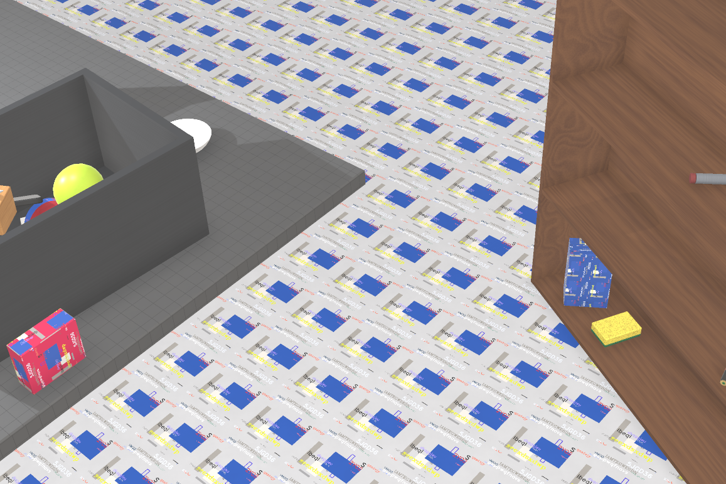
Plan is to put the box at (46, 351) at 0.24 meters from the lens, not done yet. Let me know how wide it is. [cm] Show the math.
Distance from the camera ≈ 134.1 cm
Opposite edges: (16, 372), (78, 329)
Size in pixels = √((78 − 16)² + (372 − 329)²) = 75 px
Focal length ≈ 1090 px
Actual size = distance from the camera × size in pixels / focal length = 134.1 × 75 / 1090 = 9.2 cm
